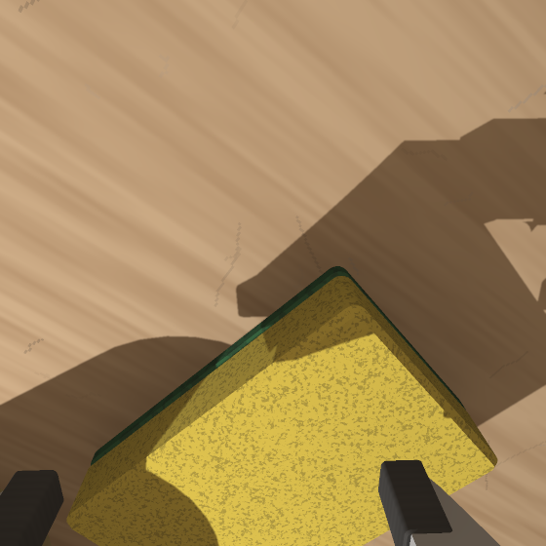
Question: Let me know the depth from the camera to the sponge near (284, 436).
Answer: 0.12 metres

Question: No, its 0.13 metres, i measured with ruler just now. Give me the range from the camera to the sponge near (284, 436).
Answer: 0.13 metres

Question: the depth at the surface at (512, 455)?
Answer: 0.18 metres

